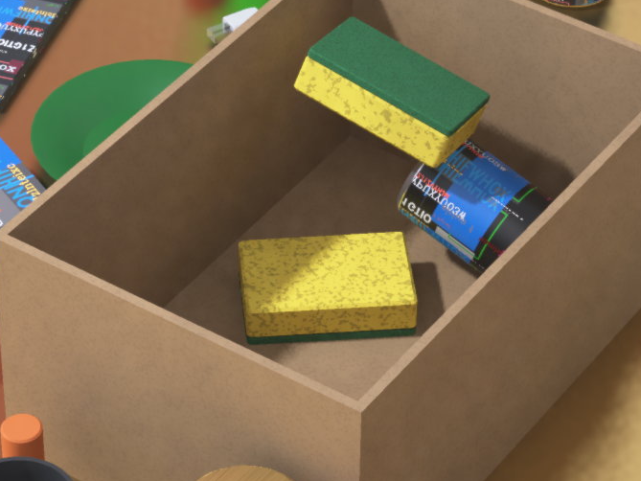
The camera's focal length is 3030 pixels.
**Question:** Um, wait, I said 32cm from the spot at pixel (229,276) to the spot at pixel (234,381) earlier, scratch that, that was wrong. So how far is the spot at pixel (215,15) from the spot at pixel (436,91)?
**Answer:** 33cm

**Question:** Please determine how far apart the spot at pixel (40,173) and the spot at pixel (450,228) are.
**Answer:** 31cm

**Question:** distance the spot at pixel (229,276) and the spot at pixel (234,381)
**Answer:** 29cm

